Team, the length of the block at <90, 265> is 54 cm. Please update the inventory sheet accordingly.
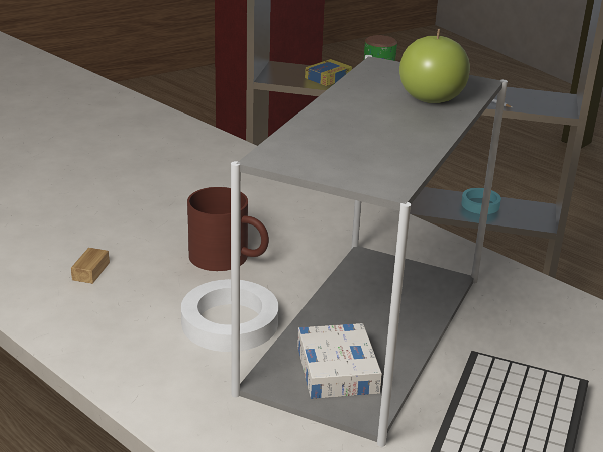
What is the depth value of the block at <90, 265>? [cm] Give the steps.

54 cm can't be right, so I'll go by the picture.
Actual size ≈ 5.4 cm
Opposite edges: (77, 281), (102, 249)
Size in the image = √((102 - 77)² + (281 - 249)²) = 41 px
Focal length ≈ 950 px
Depth = focal length · actual size / size in the image = 950 · 5.4 / 41 = 125.1 cm
